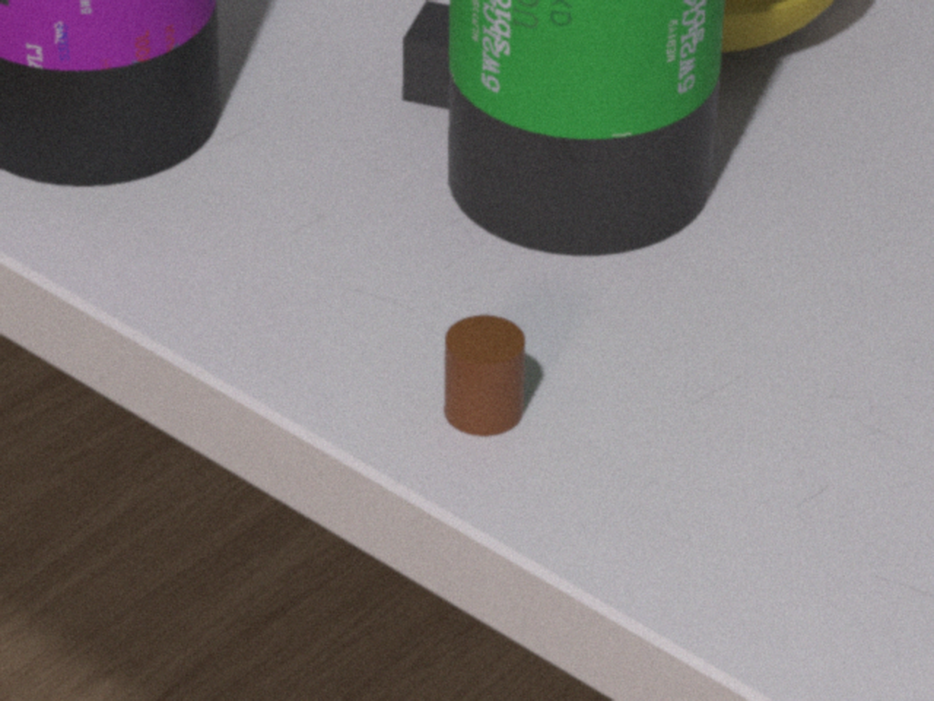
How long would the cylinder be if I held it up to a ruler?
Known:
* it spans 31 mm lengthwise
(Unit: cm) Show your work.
Physical size ≈ 3.1 cm, as given
Answer: 3.1 cm
